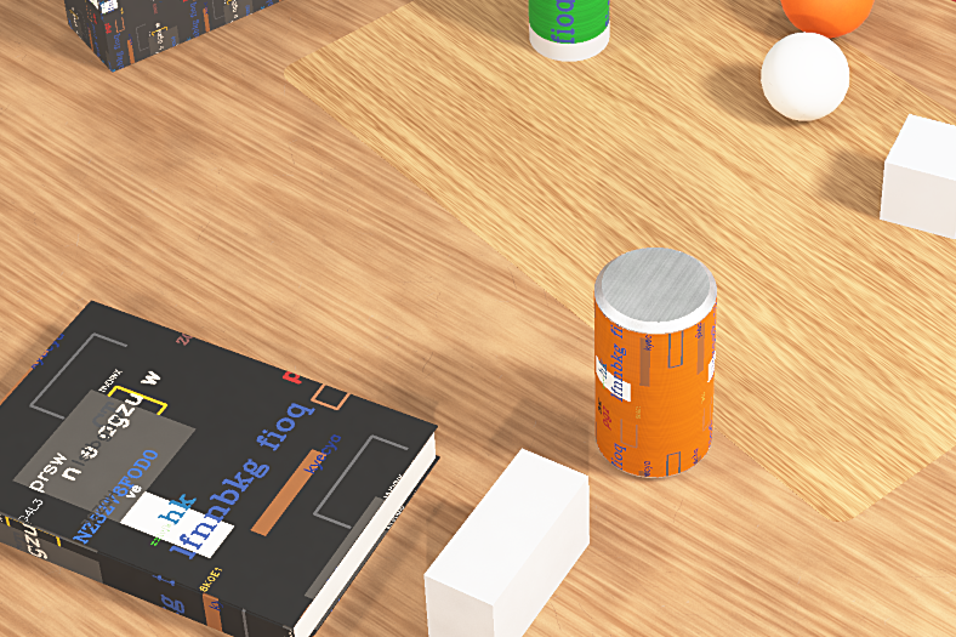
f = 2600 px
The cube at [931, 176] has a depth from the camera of 1.57 meters.
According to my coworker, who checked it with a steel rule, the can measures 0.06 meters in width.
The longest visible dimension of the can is 0.12 meters.
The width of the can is 0.06 meters.
